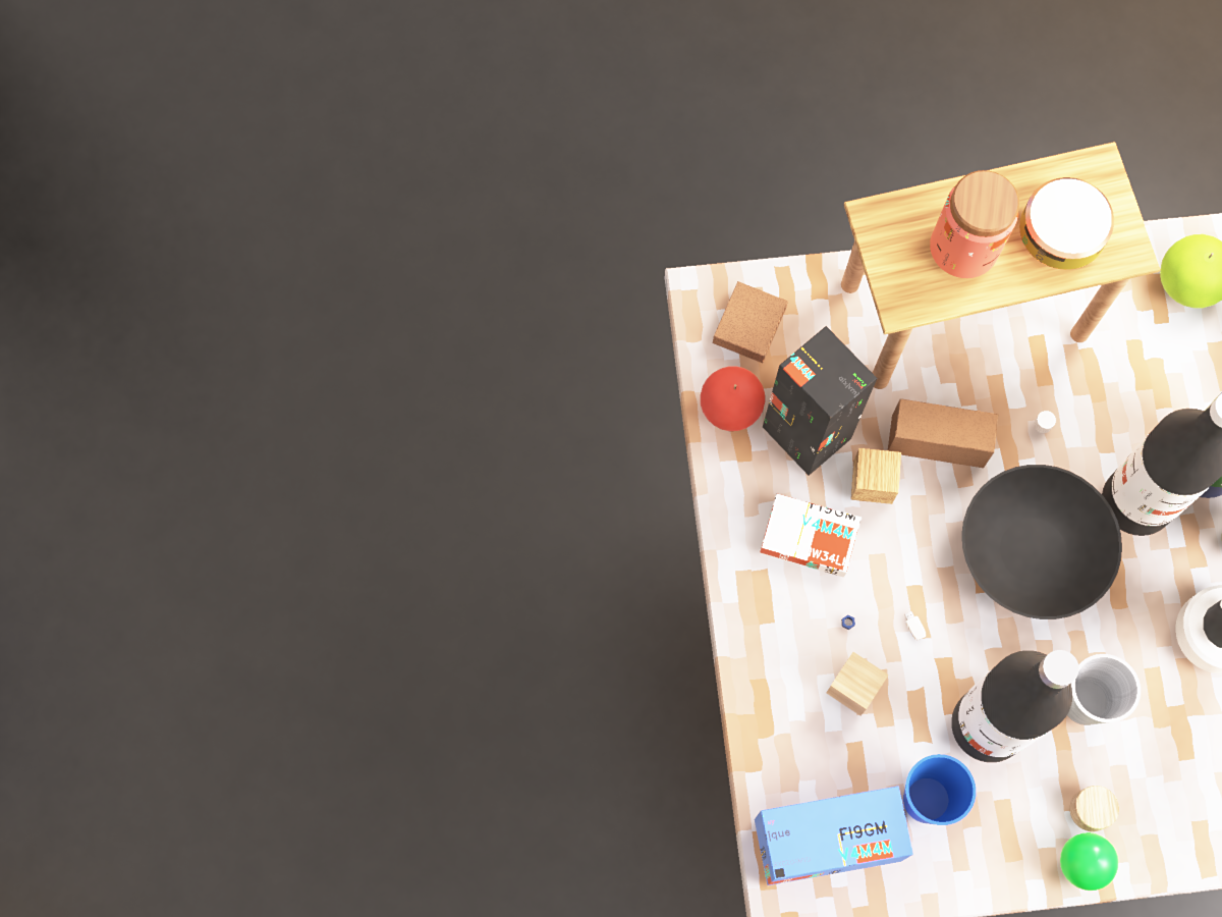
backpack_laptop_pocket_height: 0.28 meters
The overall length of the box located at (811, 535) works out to 0.09 meters.
